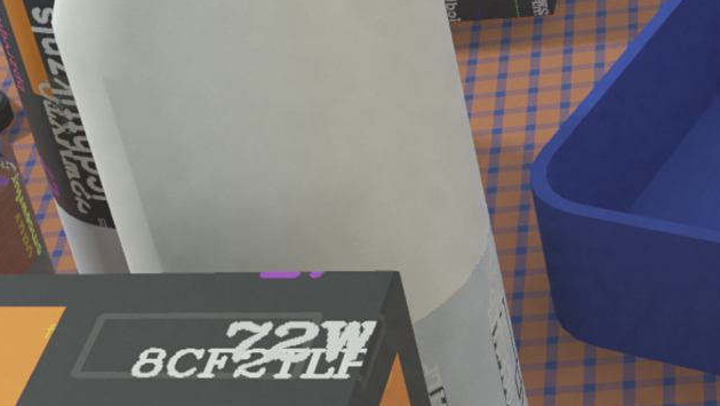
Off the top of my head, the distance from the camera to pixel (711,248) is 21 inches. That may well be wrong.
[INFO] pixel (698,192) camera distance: 31.4 inches
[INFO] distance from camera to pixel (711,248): 27.2 inches
